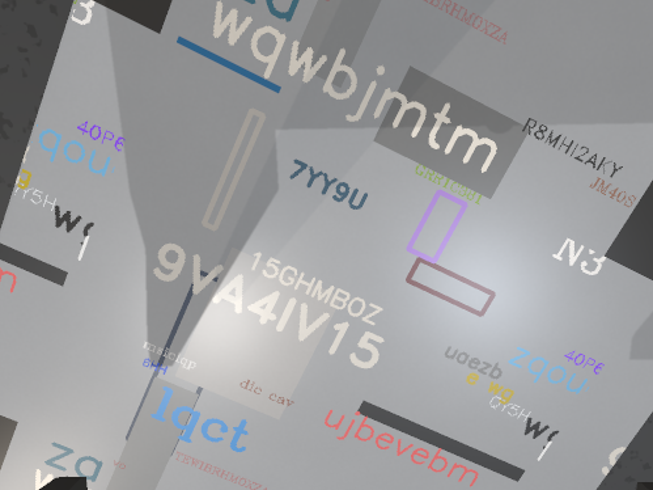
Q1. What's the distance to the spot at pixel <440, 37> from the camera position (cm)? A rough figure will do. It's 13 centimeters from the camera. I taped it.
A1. 13 centimeters

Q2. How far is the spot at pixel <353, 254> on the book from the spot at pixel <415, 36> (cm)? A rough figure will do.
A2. Approximately 5 centimeters

